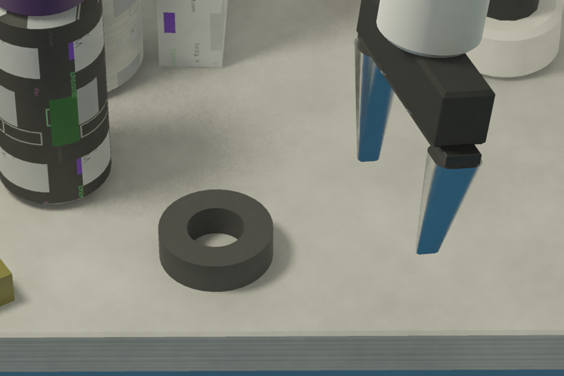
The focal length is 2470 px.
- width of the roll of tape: 0.06 m
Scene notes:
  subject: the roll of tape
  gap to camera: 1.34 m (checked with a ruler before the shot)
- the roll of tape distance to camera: 1.34 m
